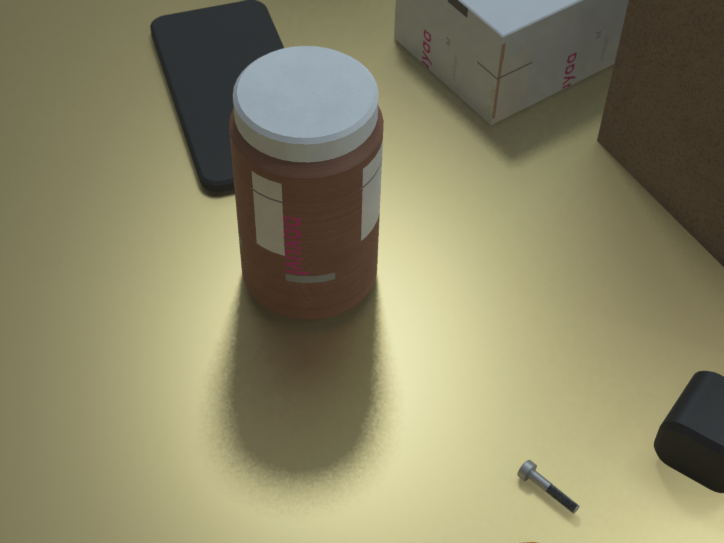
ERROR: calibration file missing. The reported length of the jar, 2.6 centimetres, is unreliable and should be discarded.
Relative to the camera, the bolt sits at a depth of 56.2 centimetres.
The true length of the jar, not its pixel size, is 13.8 centimetres.
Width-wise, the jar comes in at 6.9 centimetres.
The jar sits 54.5 centimetres from the camera.
